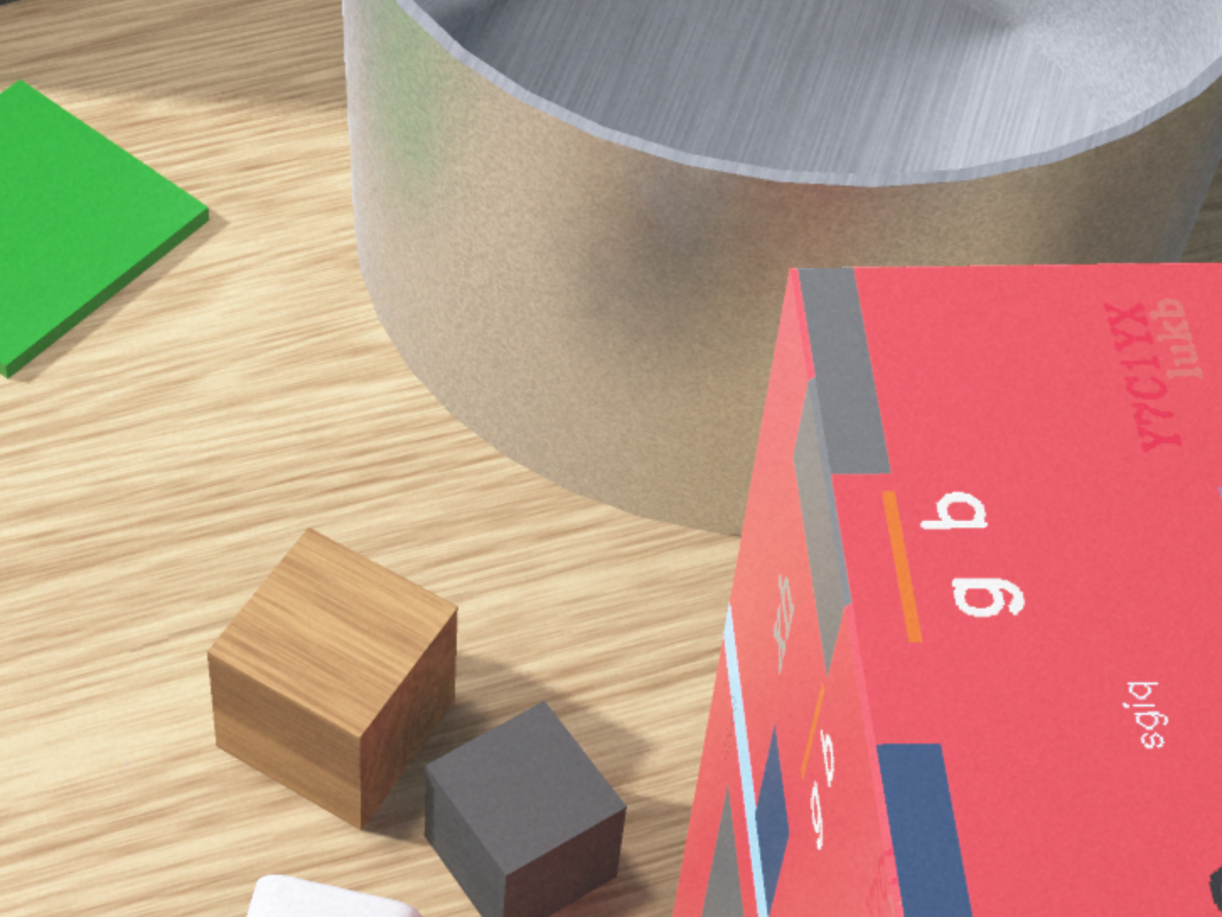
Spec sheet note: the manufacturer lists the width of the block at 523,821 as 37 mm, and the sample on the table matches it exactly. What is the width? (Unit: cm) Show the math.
Actual span ≈ 3.7 cm (given)
Answer: 3.7 cm
